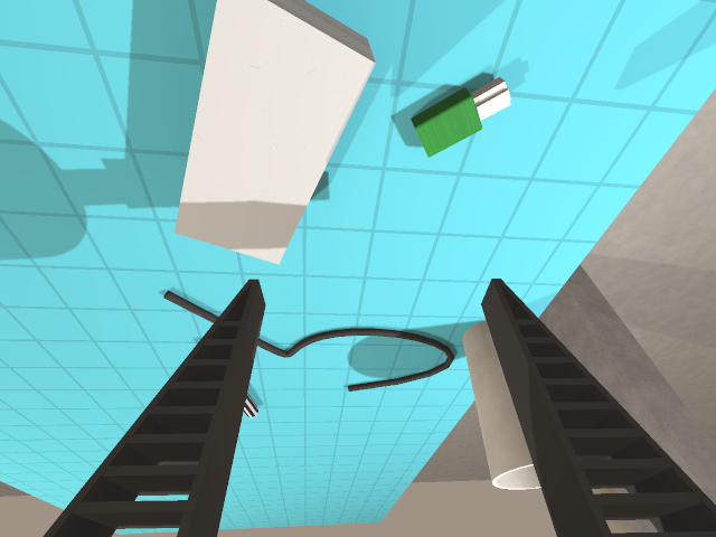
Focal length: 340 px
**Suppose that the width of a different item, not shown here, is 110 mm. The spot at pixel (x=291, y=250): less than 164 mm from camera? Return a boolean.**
false

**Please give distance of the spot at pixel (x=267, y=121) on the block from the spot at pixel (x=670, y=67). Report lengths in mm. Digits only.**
188

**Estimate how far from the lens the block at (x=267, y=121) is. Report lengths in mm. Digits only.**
131

